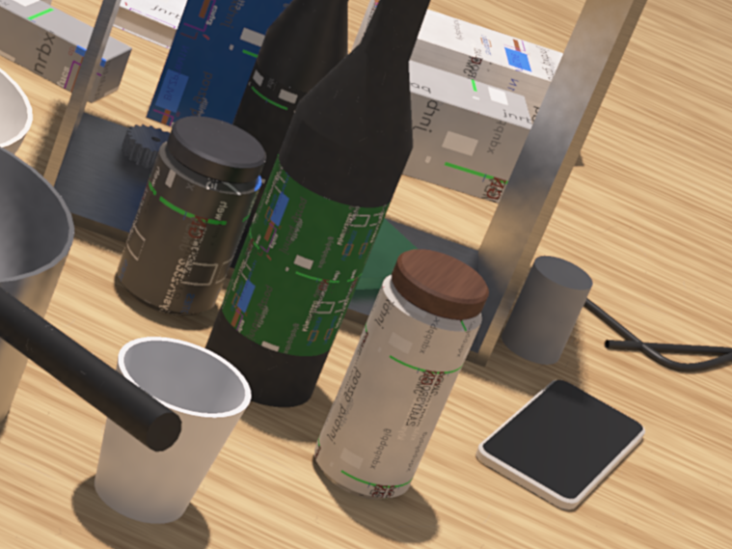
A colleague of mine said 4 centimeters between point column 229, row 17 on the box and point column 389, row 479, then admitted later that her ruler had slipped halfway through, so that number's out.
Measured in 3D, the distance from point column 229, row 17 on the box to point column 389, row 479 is 48 centimeters.
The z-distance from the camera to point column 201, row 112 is 184 centimeters.
